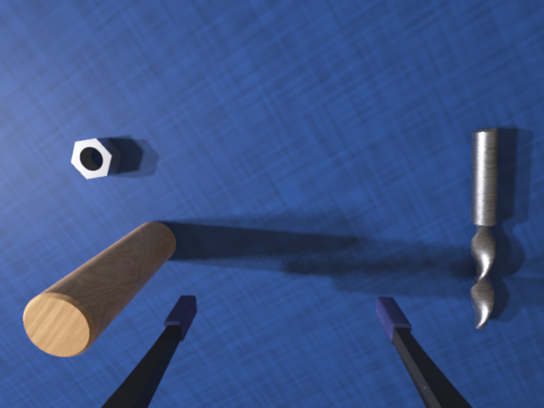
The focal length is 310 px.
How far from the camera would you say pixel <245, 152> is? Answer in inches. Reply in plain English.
It's 6.6 inches away.
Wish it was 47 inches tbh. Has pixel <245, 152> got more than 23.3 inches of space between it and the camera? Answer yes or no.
no
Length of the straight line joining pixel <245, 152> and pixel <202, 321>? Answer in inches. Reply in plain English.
Around 4.2 inches, point to point.
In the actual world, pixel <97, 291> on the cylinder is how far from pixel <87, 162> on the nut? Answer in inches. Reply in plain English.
~3.4 inches
